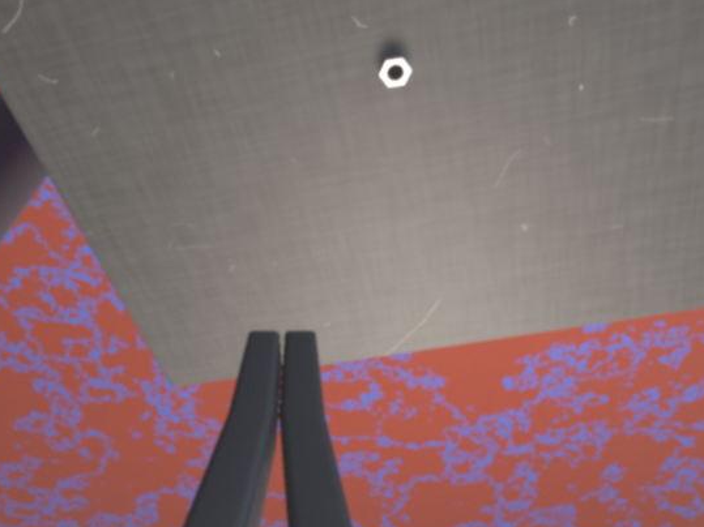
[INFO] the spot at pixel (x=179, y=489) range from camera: 2121 millimeters
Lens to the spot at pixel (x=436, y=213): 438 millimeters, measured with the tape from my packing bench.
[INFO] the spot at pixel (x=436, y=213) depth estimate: 438 millimeters
